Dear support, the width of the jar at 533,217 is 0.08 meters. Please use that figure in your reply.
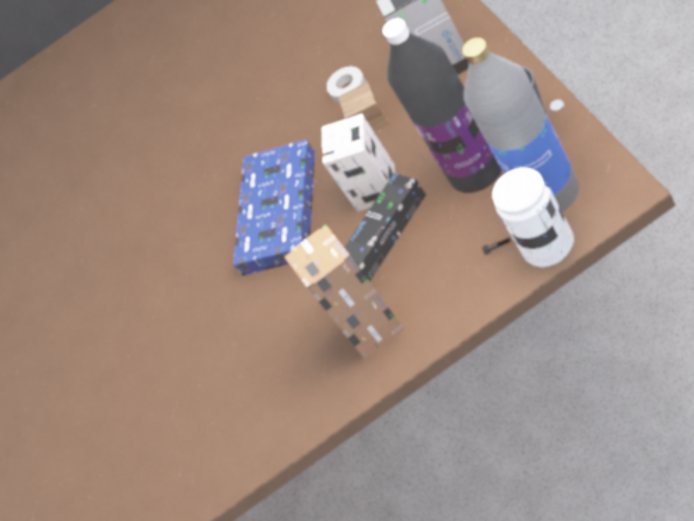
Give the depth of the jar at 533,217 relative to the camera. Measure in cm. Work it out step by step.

Physical size = 8.0 cm (from the question)
Endpoints: (509, 230), (557, 204)
Apparent size = sqrt((557 - 509)^2 + (230 - 204)^2) = 55 px
Focal length: about 1420 px
Distance from the camera = focal length * physical size / apparent size = 1420 * 8.0 / 55 = 206.5 cm
